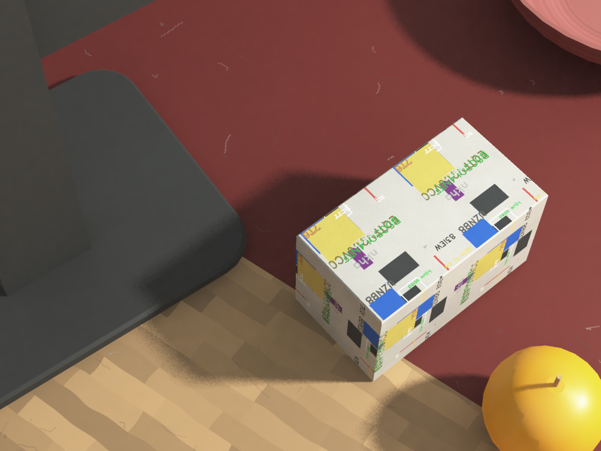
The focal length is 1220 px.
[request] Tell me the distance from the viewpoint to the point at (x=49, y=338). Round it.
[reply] about 0.68 metres
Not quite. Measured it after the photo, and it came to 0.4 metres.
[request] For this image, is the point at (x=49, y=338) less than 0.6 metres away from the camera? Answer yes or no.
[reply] yes
